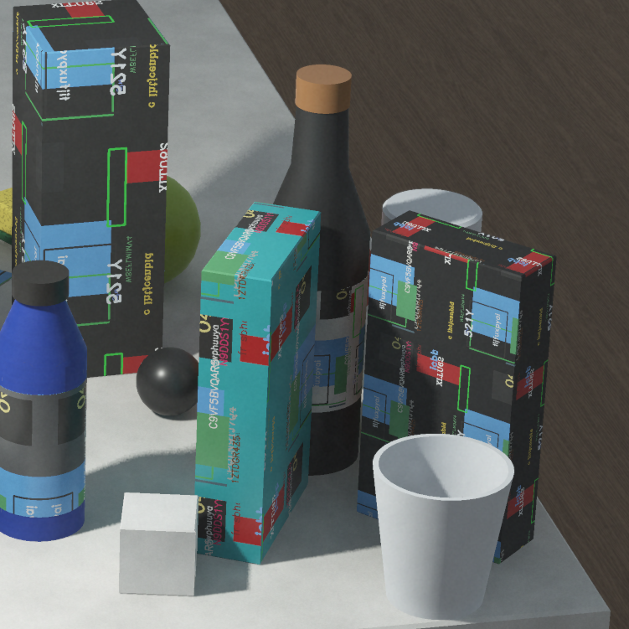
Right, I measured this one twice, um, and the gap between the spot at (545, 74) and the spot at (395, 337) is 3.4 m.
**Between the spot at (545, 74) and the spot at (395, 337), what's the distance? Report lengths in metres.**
It comes to 3.4 m.

